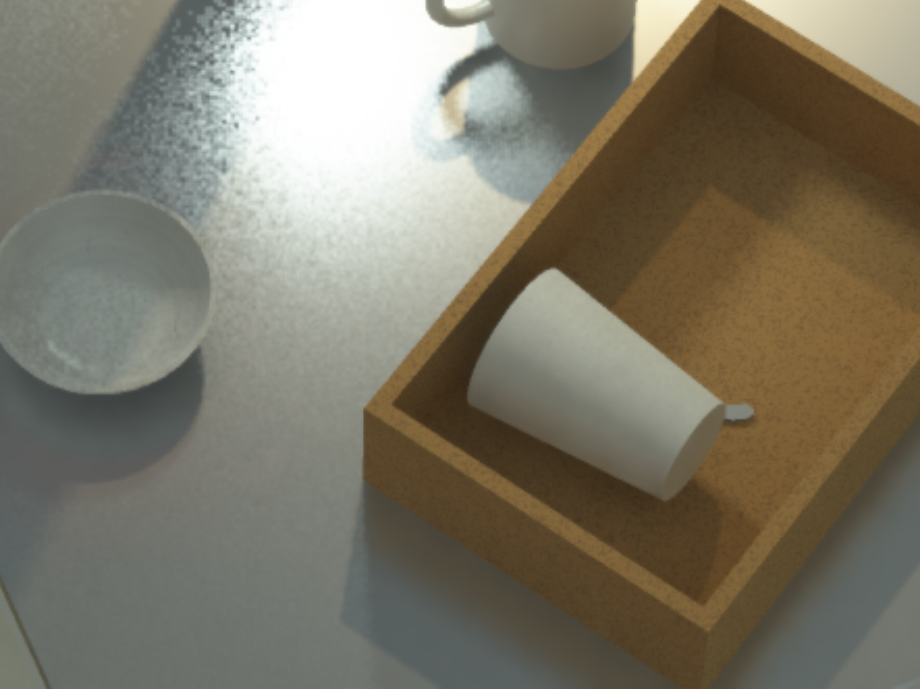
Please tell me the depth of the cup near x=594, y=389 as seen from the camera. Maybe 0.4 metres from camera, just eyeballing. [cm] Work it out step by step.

Real size: about 6.6 cm
Edge pixels: (563, 448), (639, 334)
Apparent size = sqrt((639 - 563)^2 + (448 - 334)^2) = 137 px
Focal length: about 5660 px
Distance from the camera = focal length * real size / apparent size = 5660 * 6.6 / 137 = 272.7 cm
